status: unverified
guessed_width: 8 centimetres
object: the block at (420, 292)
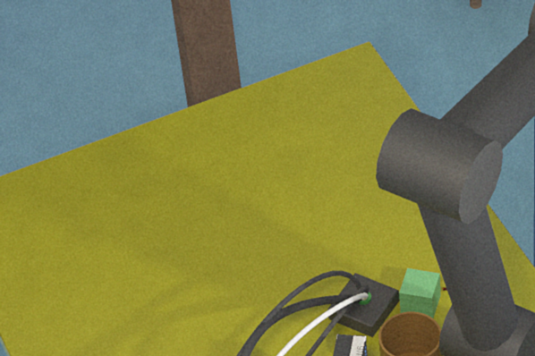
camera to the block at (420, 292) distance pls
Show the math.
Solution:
True size: about 5.7 cm
Opposite edges: (400, 289), (439, 296)
Size in pixels = sqrt((439 - 400)^2 + (296 - 289)^2) = 40 px
Focal length: about 2190 px
Distance = focal length * true size / size in pixels = 2190 * 5.7 / 40 = 312.1 cm
